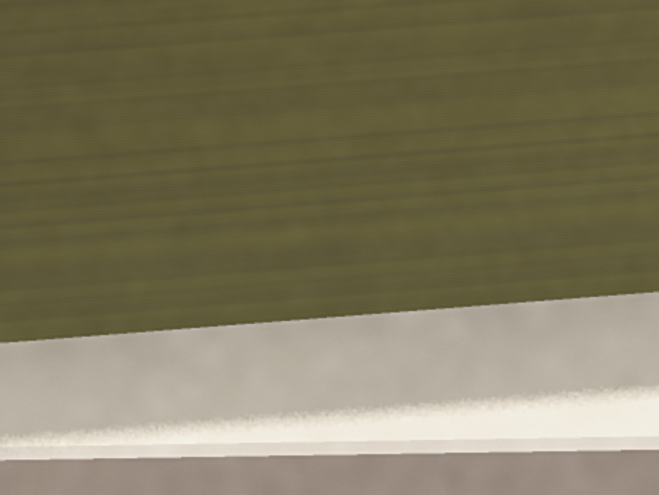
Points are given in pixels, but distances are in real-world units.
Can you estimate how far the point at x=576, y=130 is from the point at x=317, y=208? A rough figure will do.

around 2 inches

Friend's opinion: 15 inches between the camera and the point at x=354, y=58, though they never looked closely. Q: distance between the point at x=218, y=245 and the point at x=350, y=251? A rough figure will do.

around 1 inch

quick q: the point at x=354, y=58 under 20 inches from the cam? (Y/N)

N

